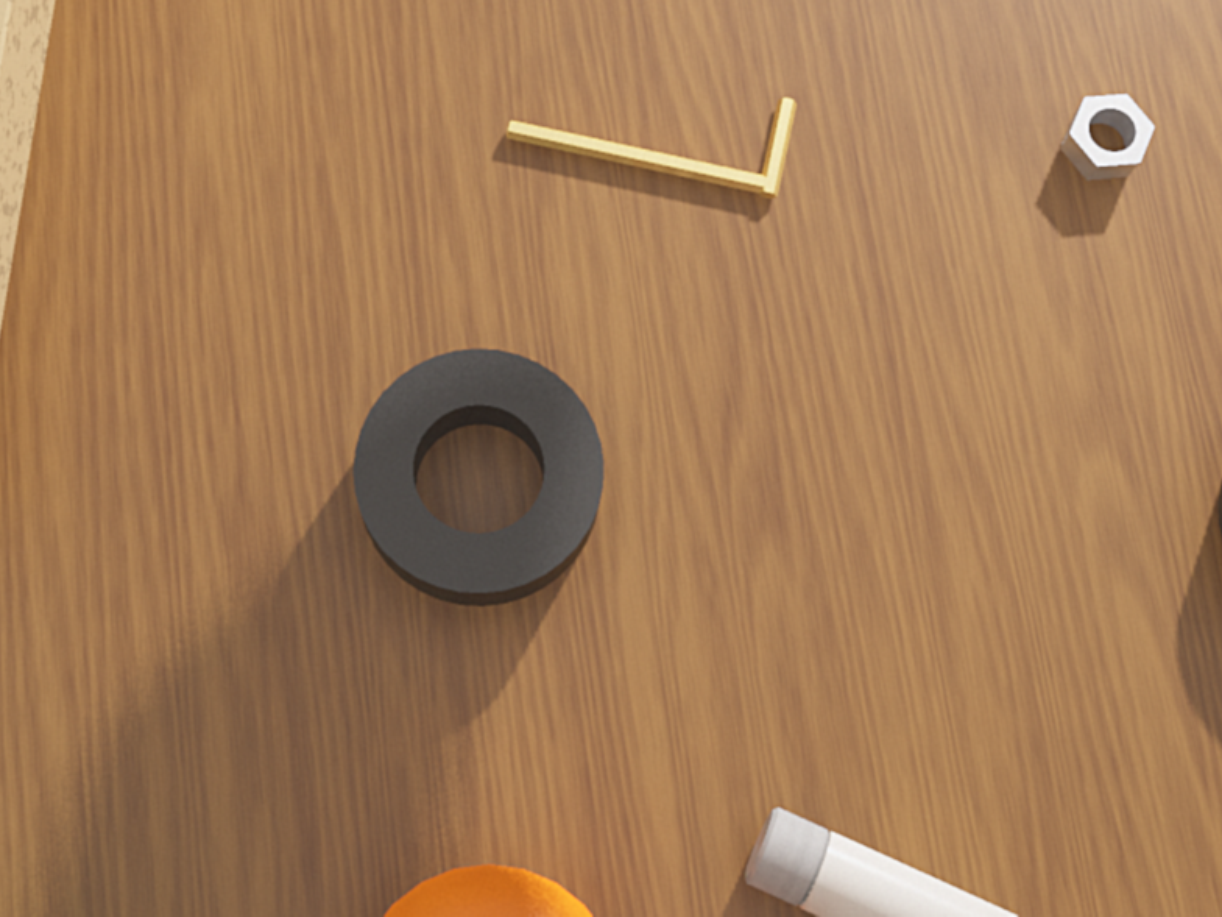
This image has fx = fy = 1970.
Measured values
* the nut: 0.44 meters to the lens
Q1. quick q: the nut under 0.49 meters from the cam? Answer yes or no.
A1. yes

